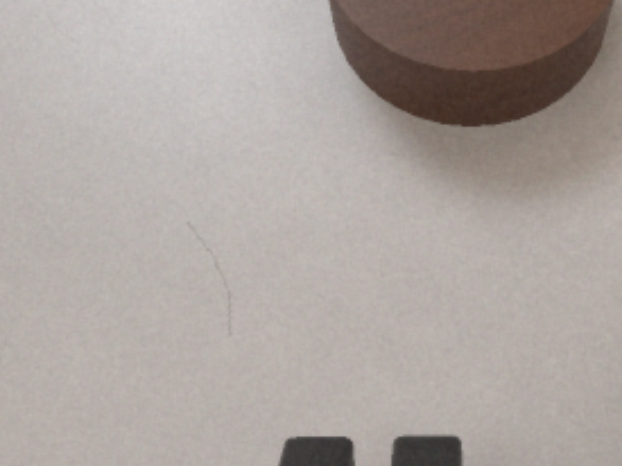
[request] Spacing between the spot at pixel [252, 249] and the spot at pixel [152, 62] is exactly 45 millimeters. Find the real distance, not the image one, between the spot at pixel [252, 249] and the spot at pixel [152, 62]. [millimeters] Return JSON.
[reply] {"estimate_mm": 45}
